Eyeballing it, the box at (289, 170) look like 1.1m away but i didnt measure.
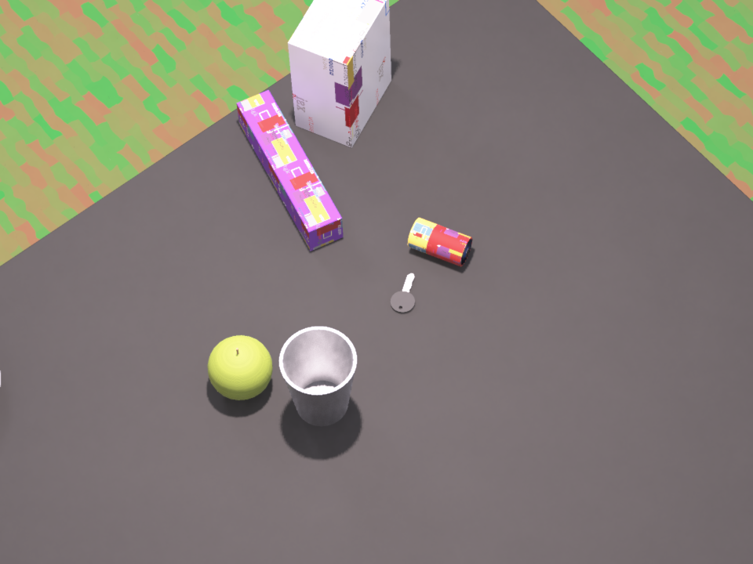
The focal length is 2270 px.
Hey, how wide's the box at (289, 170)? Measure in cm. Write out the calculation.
Distance ≈ 243.0 cm
Opposite edges: (271, 180), (308, 159)
Span in the image = √((308 − 271)² + (180 − 159)²) = 43 px
Physical span = distance × span in the image / focal length = 243.0 × 43 / 2270 = 4.6 cm
